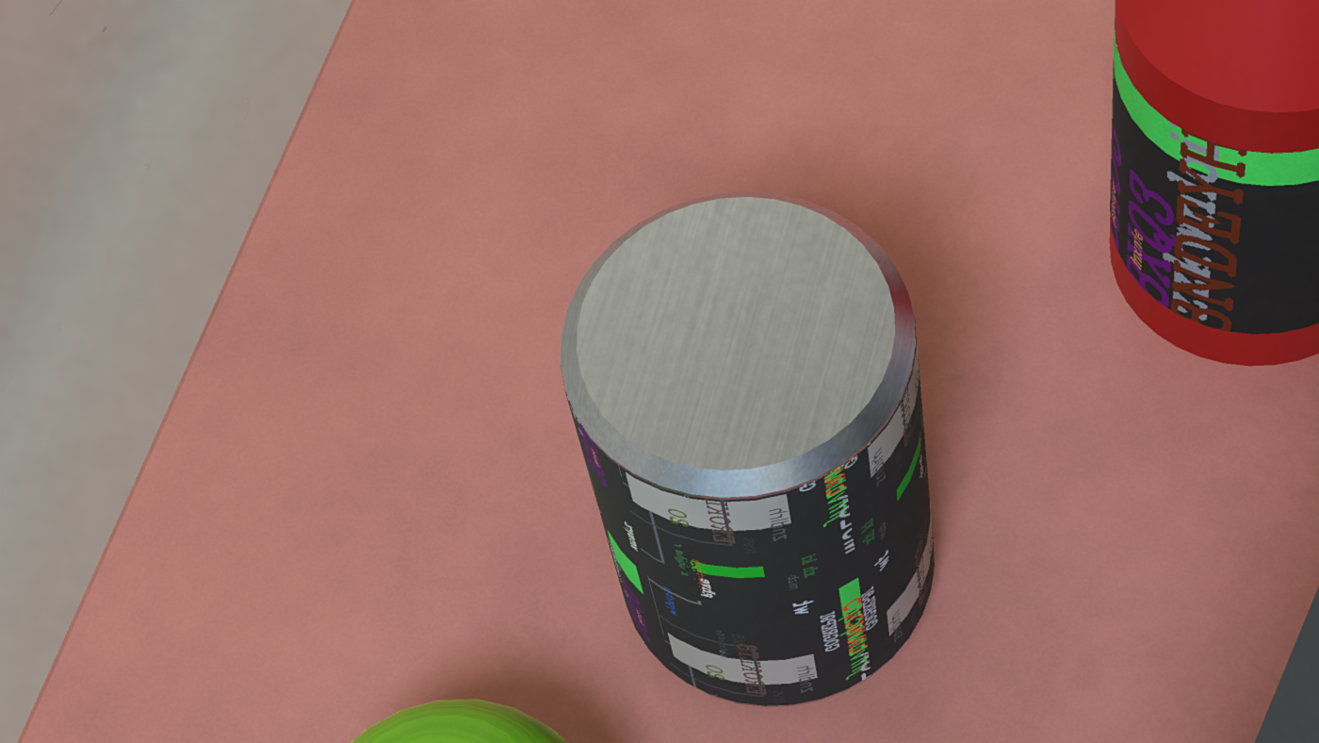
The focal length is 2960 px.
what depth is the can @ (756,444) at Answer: 59.5 centimeters
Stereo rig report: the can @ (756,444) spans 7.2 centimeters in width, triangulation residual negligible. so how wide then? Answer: 7.2 centimeters
